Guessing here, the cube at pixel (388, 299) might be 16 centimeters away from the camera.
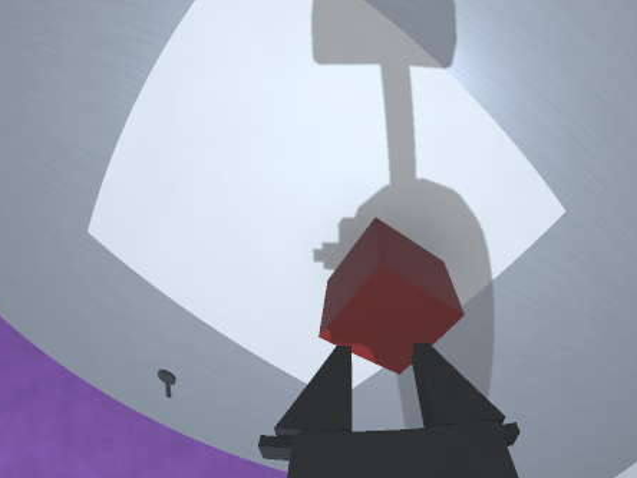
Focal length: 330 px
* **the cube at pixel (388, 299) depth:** 16.3 centimeters
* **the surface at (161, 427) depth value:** 49.3 centimeters
